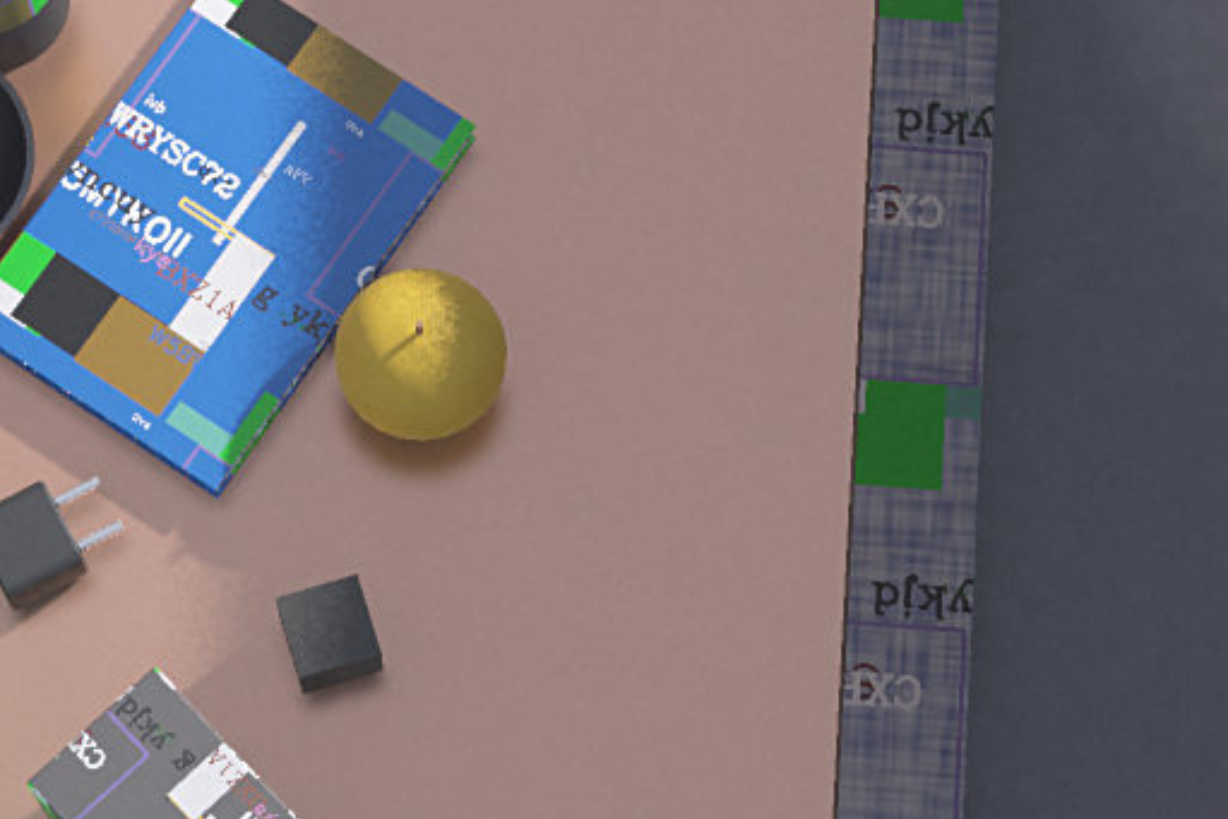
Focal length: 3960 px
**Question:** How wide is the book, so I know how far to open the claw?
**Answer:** About 12 cm.

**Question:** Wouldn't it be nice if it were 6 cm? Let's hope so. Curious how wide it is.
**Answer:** Around 12 cm, I'd say.

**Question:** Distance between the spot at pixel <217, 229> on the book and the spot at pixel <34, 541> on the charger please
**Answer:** Approximately 14 cm.

